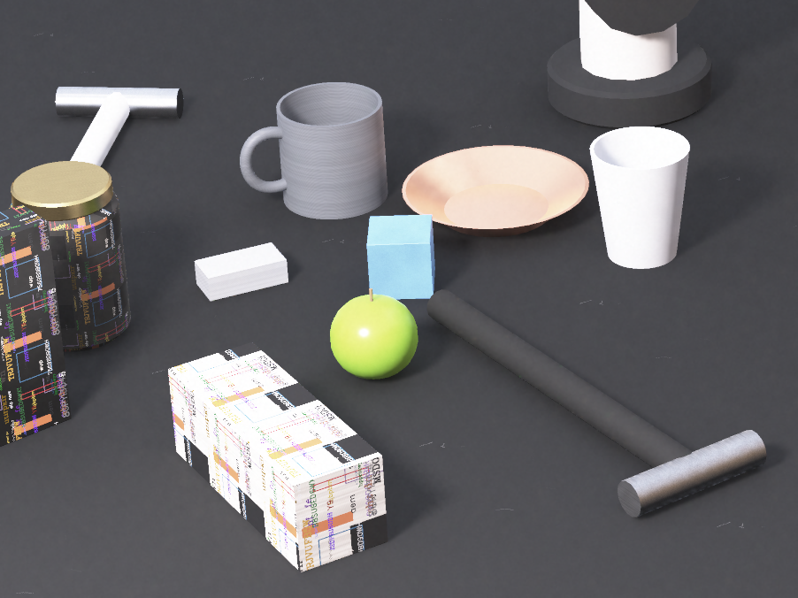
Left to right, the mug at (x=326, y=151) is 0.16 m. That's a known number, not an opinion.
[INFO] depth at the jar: 3.29 m.
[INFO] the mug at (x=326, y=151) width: 0.16 m.
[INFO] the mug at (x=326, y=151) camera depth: 3.54 m.
